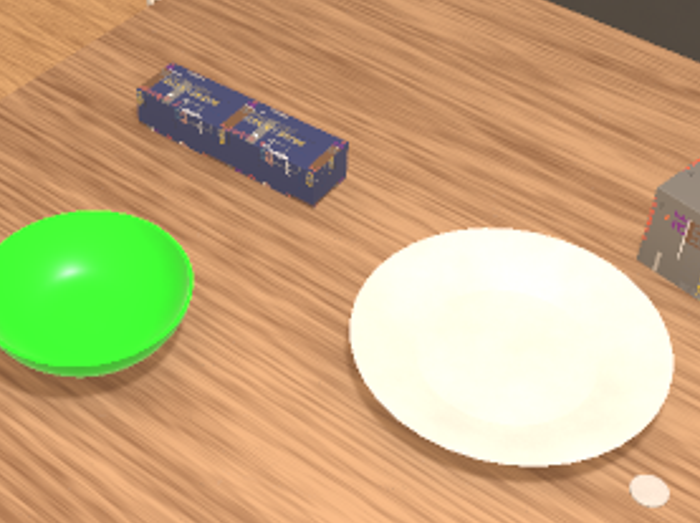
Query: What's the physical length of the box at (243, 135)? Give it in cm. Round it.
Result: 19
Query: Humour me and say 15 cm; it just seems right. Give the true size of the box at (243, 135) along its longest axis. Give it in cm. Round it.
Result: 19
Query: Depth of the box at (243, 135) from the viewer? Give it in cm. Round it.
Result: 105
